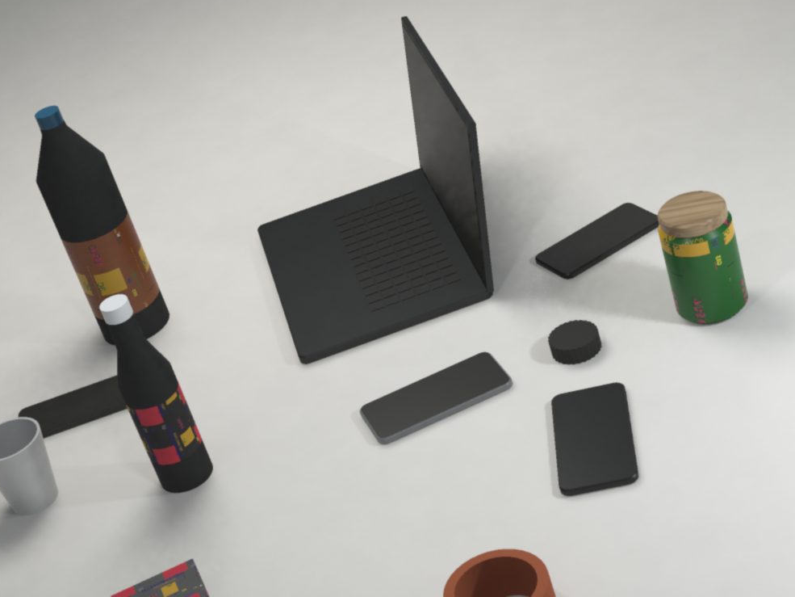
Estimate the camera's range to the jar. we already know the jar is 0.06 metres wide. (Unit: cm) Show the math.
Physical size = 6.0 cm, as given
Edges: (665, 265), (738, 249)
Size in the image = √((738 - 665)² + (265 - 249)²) = 75 px
Focal length ≈ 1770 px
Depth = focal length · physical size / size in the image = 1770 · 6.0 / 75 = 141.6 cm
